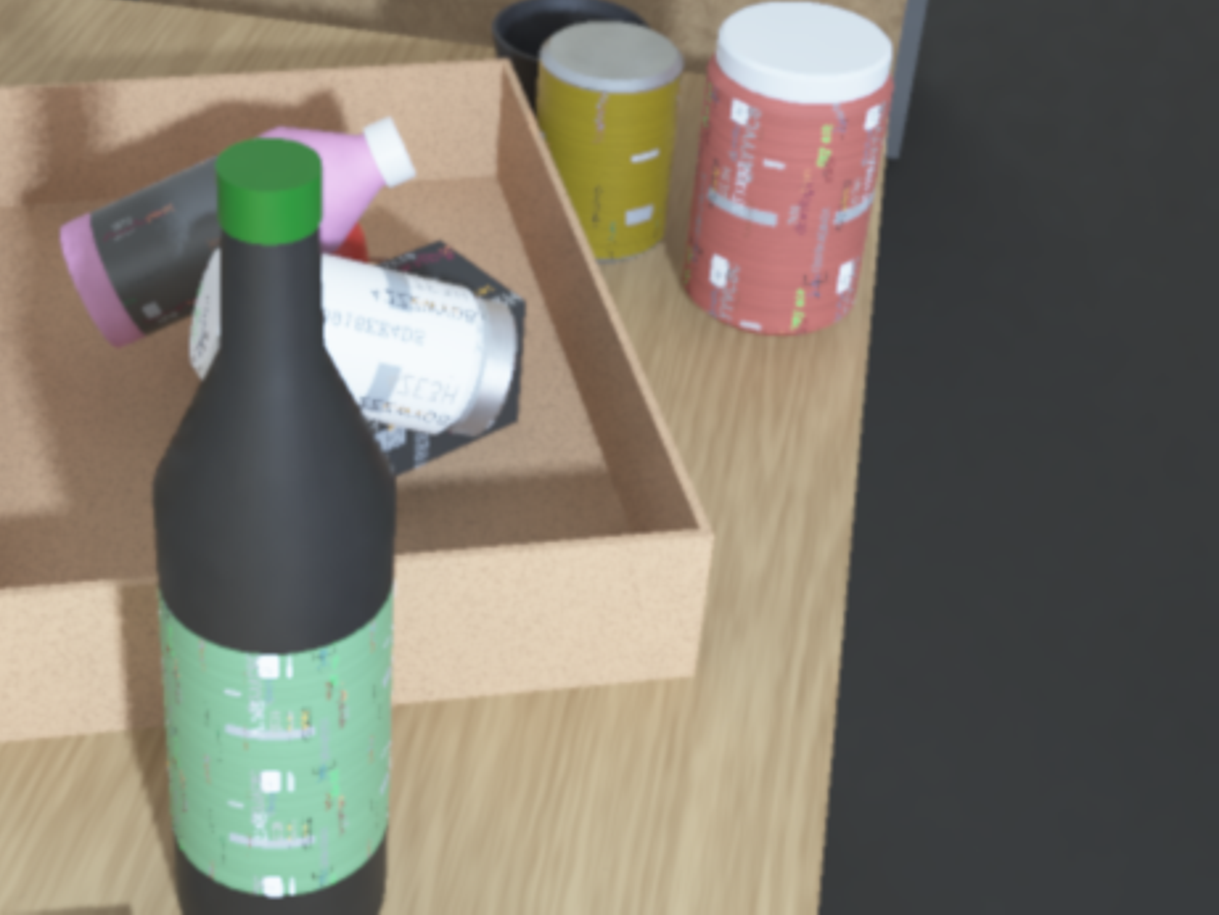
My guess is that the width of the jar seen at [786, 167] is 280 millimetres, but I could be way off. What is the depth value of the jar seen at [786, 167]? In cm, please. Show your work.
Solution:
Real size ≈ 8.5 cm
Edges: (699, 154), (873, 183)
Size in the image = √((873 - 699)² + (183 - 154)²) = 176 px
Focal length ≈ 2000 px
Distance from the camera = focal length × real size / size in the image = 2000 × 8.5 / 176 = 96.6 cm
